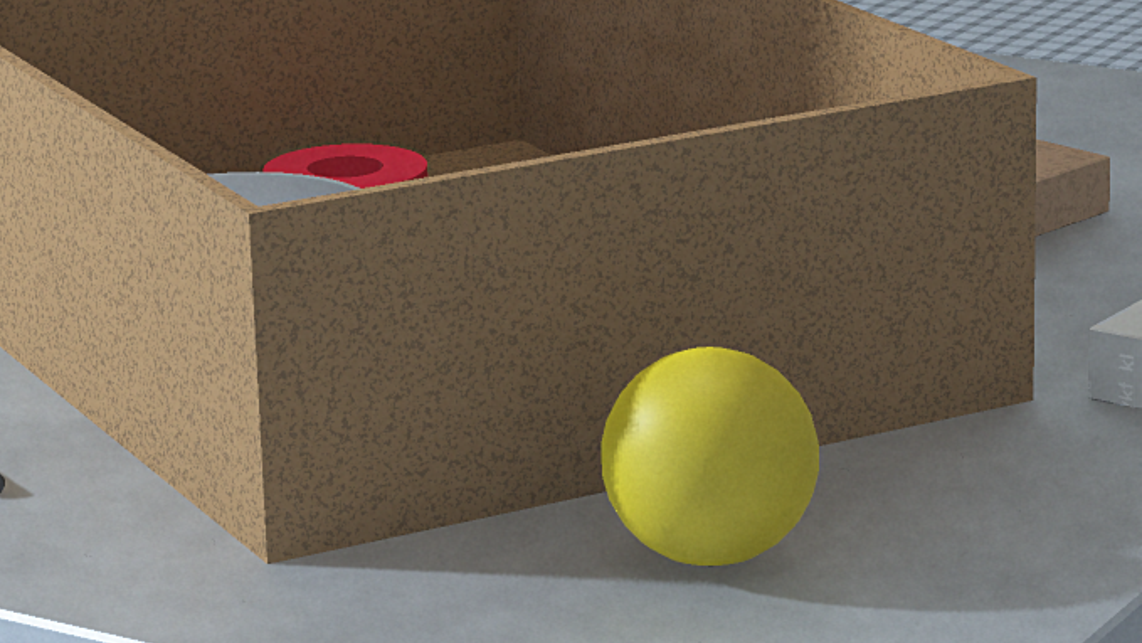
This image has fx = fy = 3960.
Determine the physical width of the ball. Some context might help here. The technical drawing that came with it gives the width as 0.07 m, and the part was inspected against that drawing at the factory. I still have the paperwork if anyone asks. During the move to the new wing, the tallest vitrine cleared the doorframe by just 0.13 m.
0.07 m

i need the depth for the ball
1.27 m

